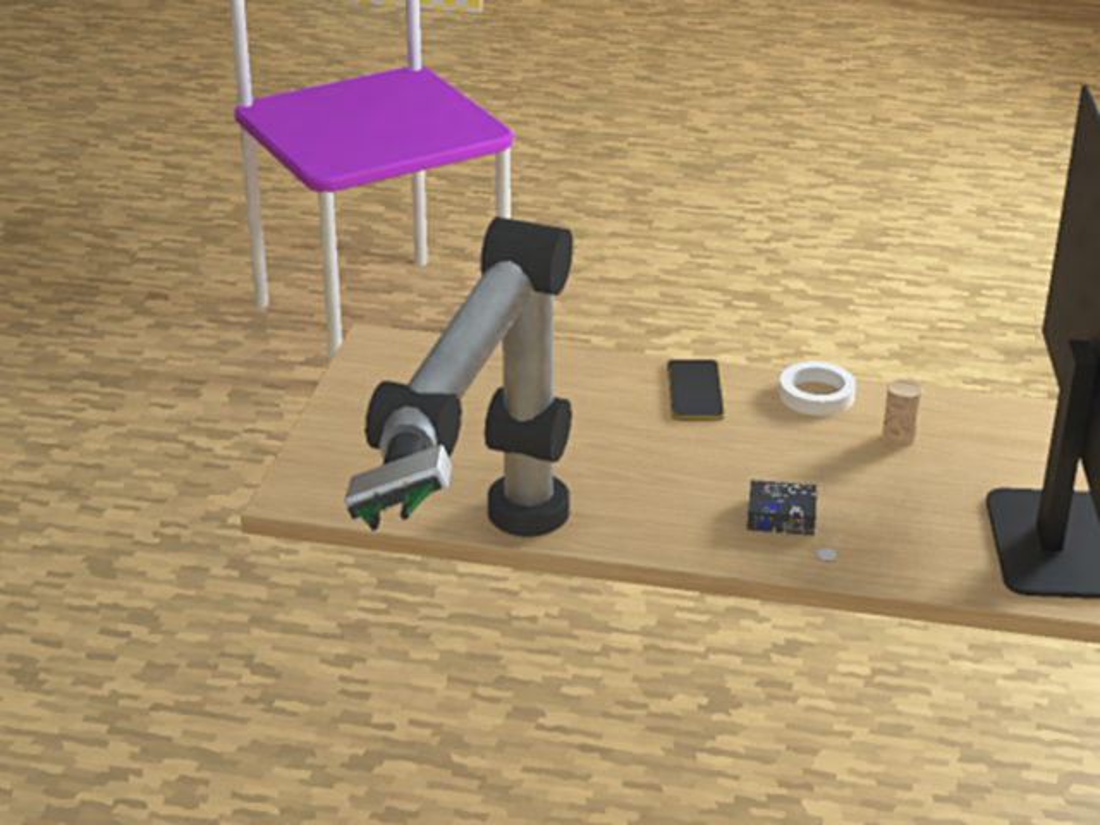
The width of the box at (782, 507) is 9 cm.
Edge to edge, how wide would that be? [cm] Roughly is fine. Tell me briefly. From what you told me, 9 cm.
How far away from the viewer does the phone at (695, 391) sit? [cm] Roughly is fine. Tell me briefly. Depth: 302 cm.
